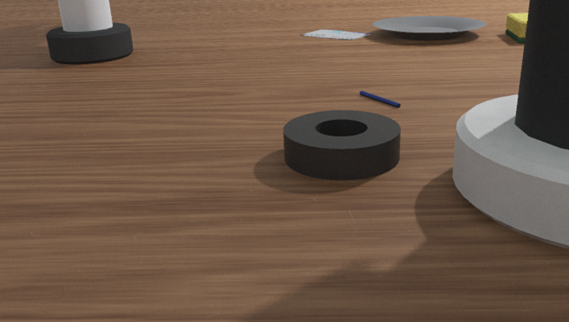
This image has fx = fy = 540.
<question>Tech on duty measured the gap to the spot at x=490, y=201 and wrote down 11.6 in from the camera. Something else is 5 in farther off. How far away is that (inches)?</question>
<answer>16.6</answer>
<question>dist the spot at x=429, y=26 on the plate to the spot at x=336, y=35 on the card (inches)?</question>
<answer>6.4</answer>
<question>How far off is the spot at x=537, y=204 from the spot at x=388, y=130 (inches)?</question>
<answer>5.1</answer>
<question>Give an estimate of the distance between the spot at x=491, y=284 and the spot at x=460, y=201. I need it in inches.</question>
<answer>3.3</answer>
